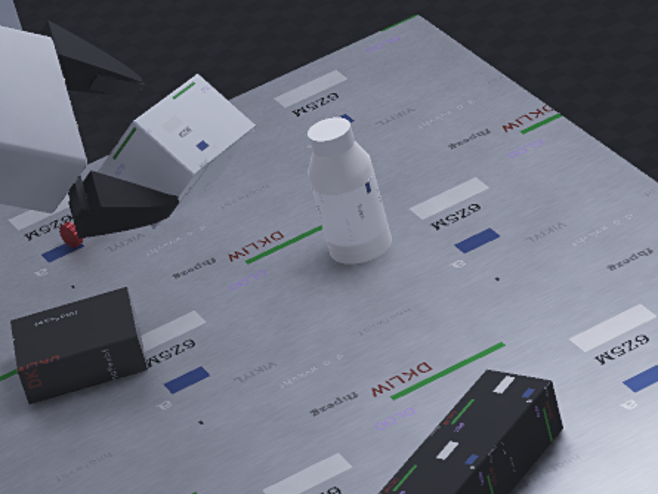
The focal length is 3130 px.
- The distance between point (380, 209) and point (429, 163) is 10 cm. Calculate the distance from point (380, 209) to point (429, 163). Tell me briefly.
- Using the given value, 10 cm.
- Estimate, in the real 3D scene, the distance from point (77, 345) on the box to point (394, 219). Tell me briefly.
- Straight line: 23 cm.
